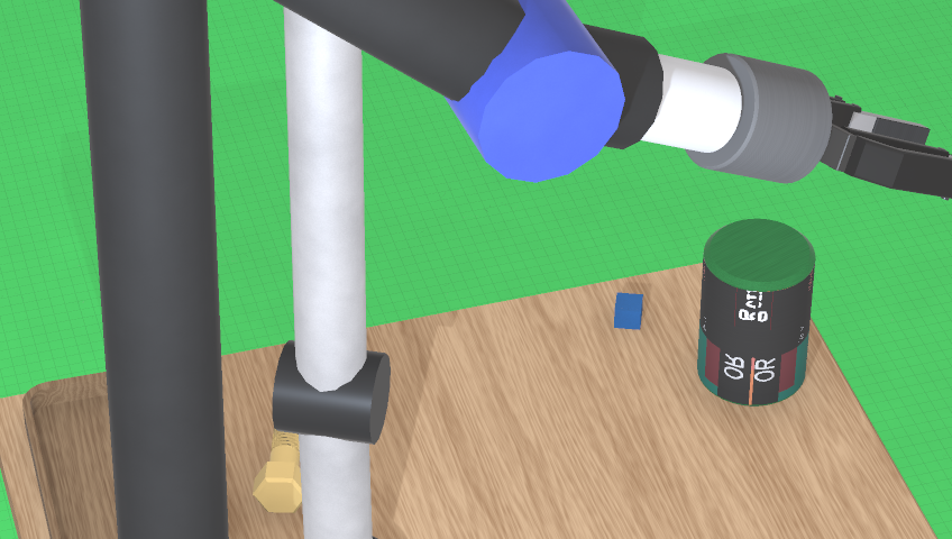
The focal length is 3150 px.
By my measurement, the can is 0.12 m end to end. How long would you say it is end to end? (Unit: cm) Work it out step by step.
True span = 12.0 cm, as given
Answer: 12.0 cm
